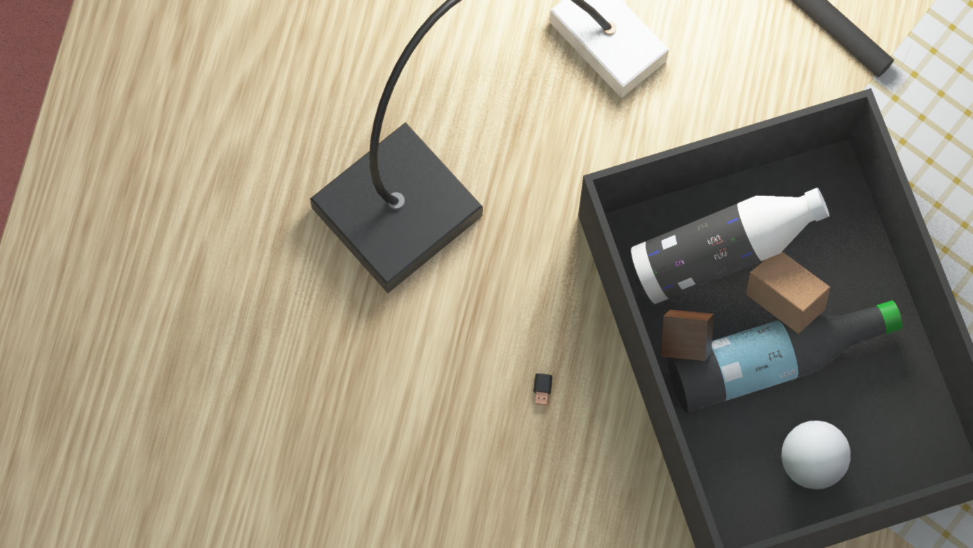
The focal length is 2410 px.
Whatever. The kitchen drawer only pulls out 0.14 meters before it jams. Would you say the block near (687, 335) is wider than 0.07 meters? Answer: No.
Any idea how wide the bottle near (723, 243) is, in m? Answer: 0.06
